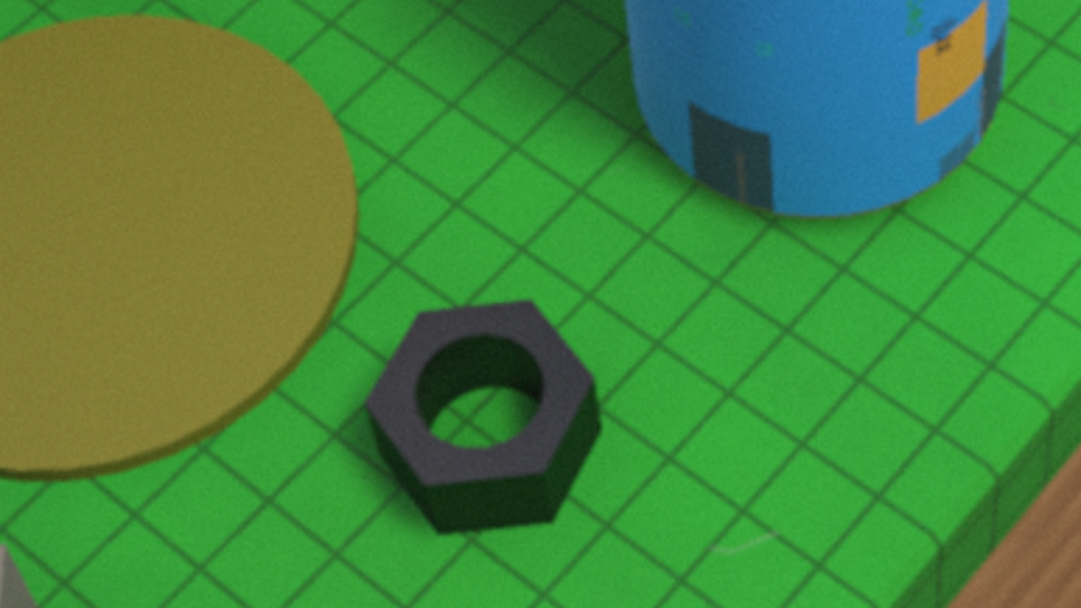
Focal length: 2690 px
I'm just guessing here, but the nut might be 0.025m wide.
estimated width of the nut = 0.036m
